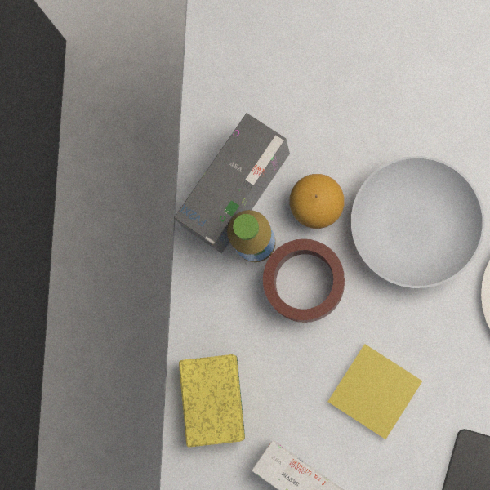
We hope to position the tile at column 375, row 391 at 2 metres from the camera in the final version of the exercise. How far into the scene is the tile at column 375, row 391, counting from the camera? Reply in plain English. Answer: Seen from the camera, the tile at column 375, row 391 lies at a depth of 1.45 metres.
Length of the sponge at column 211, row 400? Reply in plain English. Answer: The true length of the sponge at column 211, row 400, not its pixel size, is 0.11 metres.
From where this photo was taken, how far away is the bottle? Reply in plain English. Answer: The bottle has a depth from the camera of 1.34 metres.
